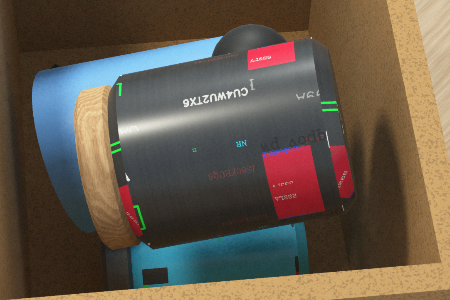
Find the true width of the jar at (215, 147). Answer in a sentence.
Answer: The jar at (215, 147) has a width of 77 mm.
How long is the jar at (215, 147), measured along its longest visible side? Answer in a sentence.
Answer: Along its longest axis, the jar at (215, 147) measures 114 mm.
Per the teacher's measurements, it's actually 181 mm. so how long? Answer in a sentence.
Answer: The longest visible dimension of the jar at (215, 147) is 181 mm.
